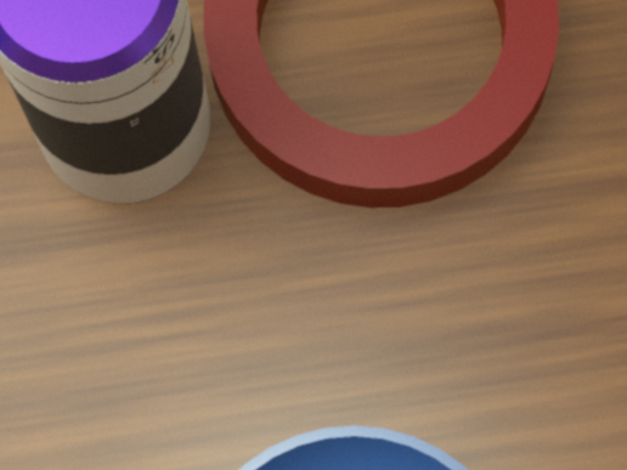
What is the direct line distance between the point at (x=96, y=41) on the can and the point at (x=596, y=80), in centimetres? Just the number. 20
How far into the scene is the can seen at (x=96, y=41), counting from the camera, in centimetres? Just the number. 62
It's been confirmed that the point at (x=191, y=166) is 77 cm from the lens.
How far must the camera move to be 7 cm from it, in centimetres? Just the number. 70
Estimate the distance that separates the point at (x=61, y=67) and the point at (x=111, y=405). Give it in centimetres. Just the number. 15
